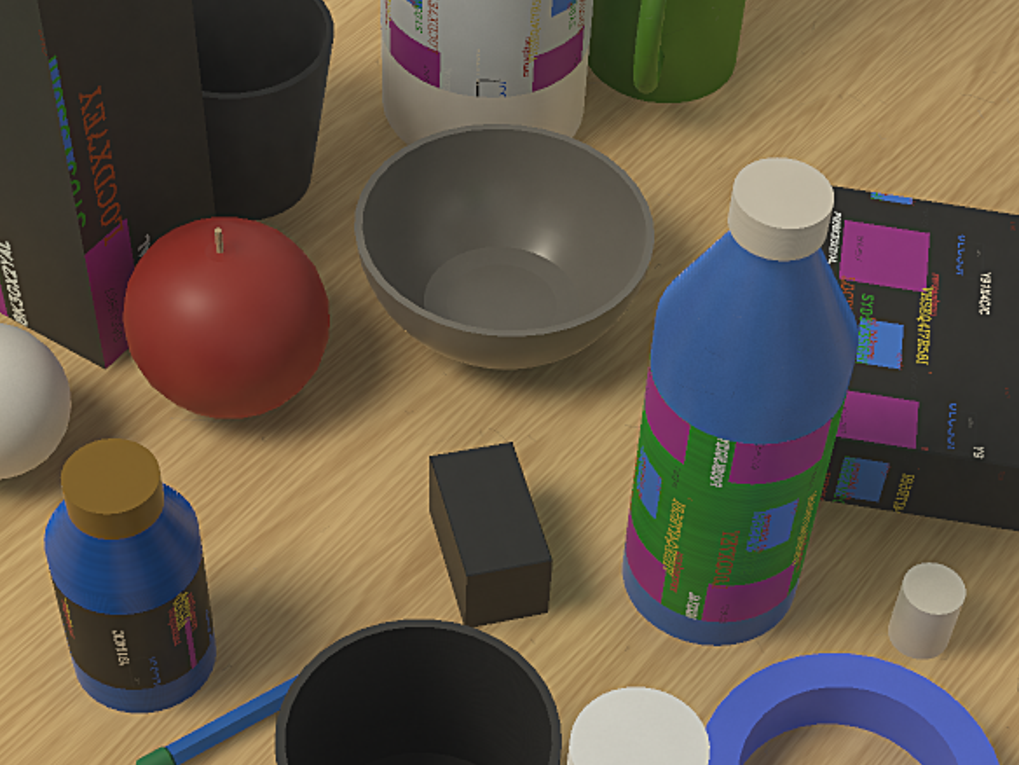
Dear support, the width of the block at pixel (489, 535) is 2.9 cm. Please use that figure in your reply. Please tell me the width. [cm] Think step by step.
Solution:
Real size ≈ 2.9 cm (given)
No estimate is needed, so the answer is 2.9 cm.
